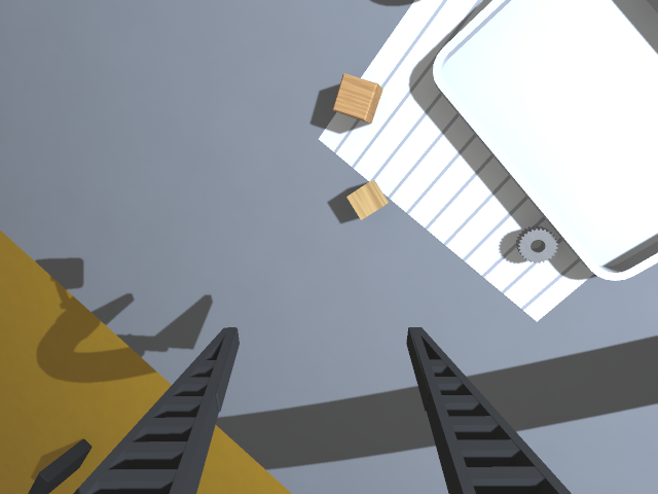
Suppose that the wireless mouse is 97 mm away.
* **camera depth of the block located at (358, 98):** 334 mm
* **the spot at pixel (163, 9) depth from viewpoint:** 404 mm
